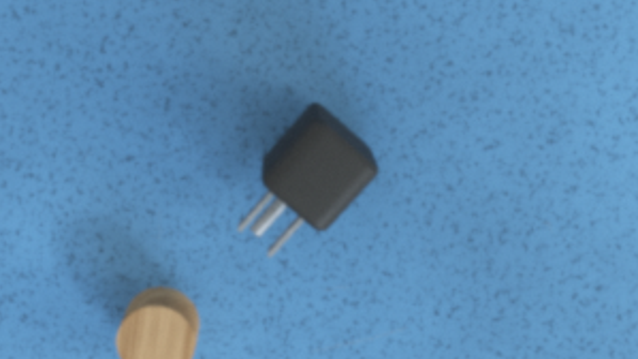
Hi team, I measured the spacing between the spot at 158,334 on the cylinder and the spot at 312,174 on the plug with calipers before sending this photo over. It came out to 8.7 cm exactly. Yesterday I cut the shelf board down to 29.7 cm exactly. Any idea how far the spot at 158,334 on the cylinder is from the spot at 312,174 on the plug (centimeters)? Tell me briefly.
I get 8.7 cm.
